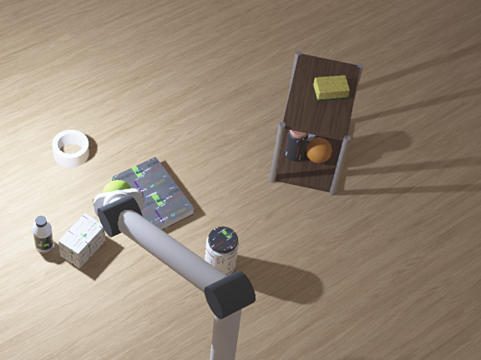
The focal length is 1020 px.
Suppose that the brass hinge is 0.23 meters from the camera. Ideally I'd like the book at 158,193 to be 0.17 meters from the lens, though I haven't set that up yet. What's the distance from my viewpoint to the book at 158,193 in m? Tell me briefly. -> Around 2.94 meters.
